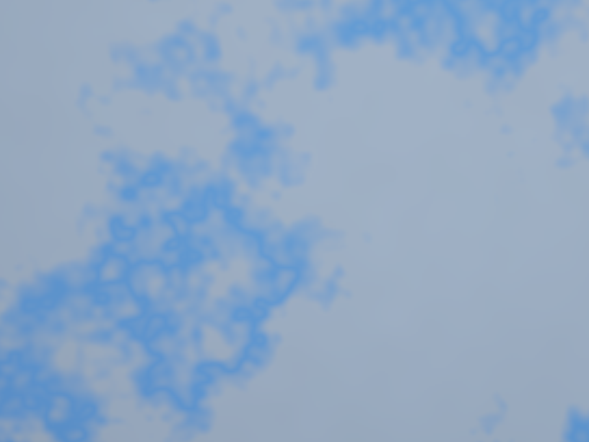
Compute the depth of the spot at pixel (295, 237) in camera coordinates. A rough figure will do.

15 centimetres

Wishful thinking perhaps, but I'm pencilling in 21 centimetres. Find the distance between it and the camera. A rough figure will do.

15 centimetres

